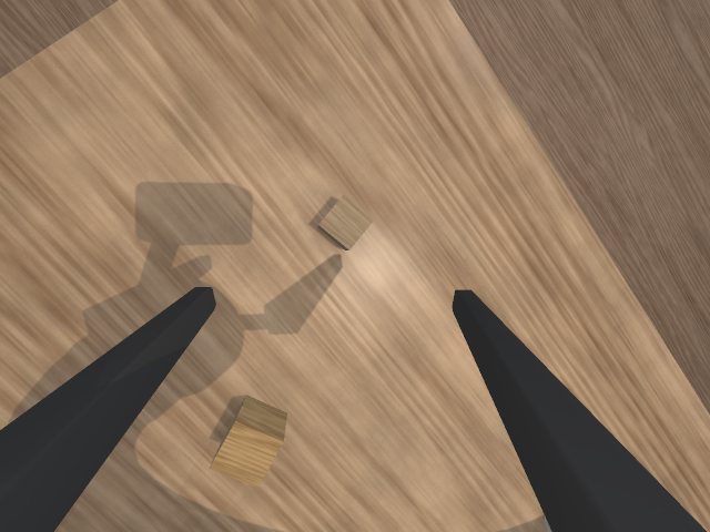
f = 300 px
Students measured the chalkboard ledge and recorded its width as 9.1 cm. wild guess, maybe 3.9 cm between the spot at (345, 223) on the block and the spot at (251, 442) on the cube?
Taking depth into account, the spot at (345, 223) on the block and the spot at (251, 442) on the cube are 16.9 cm apart.
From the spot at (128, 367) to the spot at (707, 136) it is 181.3 cm.
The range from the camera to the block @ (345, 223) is 21.6 cm.
